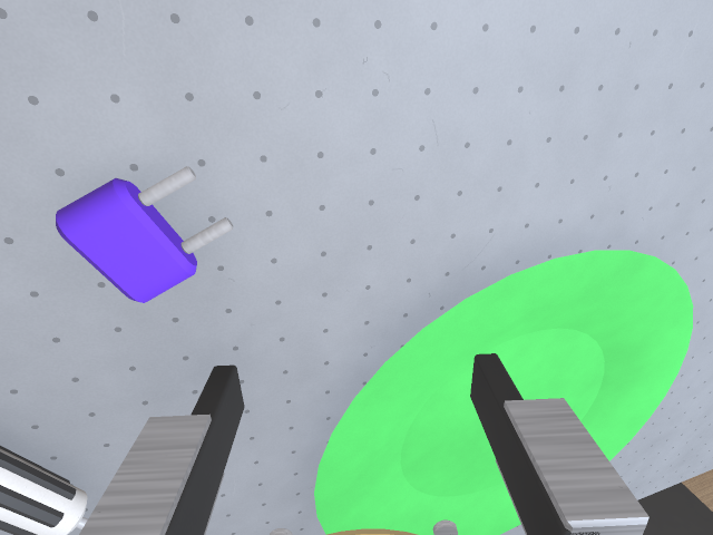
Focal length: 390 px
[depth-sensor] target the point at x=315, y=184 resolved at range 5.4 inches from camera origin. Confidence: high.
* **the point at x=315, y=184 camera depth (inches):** 5.4
